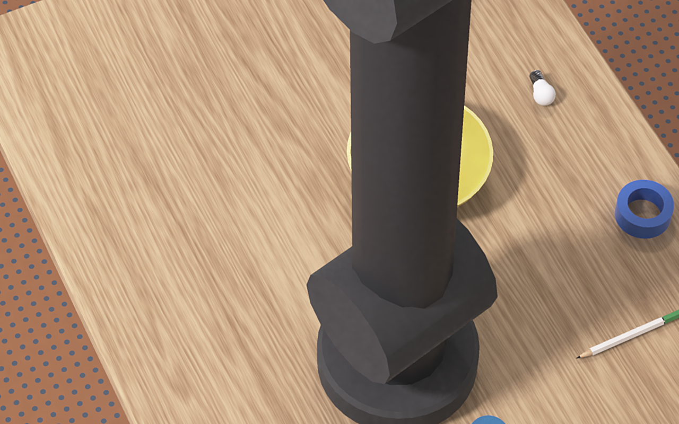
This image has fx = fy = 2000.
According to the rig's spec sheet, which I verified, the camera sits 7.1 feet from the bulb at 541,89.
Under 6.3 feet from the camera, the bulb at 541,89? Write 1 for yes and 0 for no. 0
